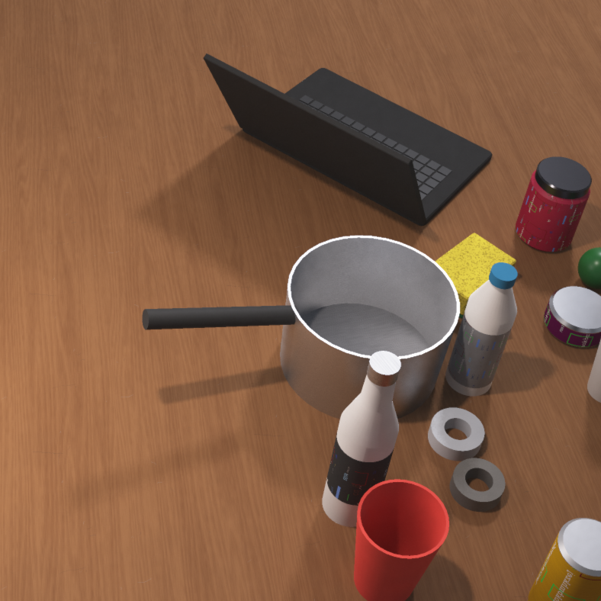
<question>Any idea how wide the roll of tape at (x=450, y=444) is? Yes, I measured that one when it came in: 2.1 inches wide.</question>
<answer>According to the information above, 2.1 inches.</answer>
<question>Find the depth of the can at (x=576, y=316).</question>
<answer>That's 49.5 inches.</answer>
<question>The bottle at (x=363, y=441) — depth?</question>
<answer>That's 37.8 inches.</answer>
